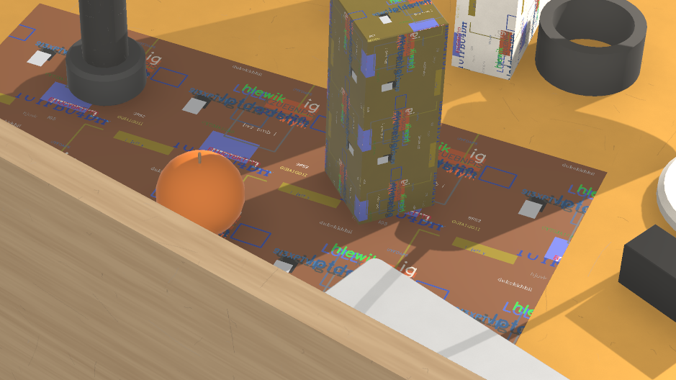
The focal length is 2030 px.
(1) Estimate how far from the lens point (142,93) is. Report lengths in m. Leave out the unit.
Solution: 1.8
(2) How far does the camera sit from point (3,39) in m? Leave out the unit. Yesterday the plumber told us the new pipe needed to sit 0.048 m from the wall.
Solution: 1.9
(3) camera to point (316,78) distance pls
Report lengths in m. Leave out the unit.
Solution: 1.9
